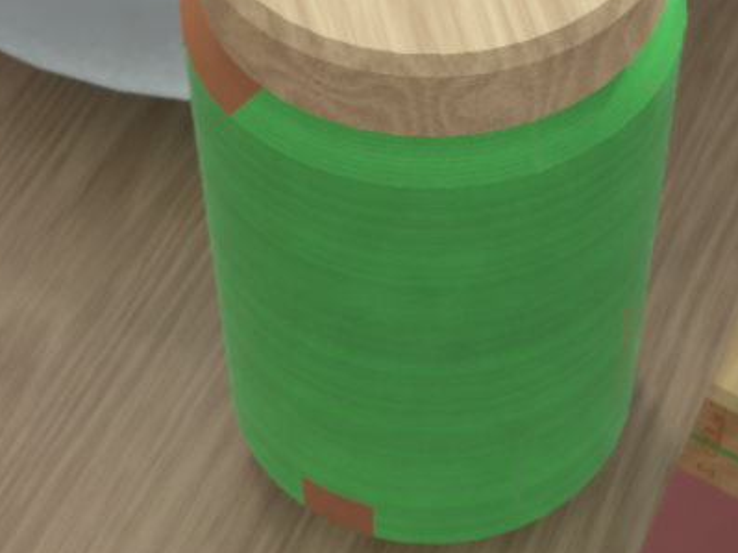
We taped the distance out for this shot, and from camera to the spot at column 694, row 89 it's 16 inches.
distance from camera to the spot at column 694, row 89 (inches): 16
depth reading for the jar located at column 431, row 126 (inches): 10
